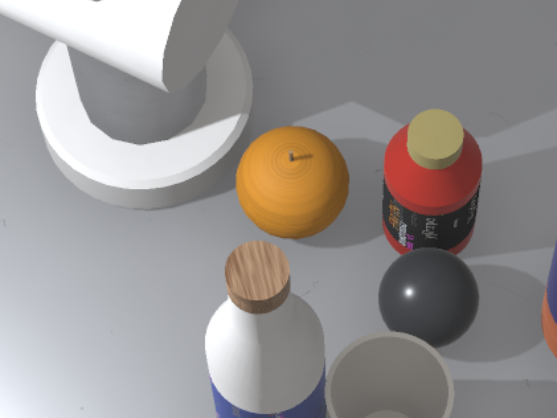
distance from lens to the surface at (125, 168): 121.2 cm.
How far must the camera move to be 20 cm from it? Going by the figure you gave, it's 101.2 cm.
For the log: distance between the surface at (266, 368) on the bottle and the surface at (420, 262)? 16.6 cm
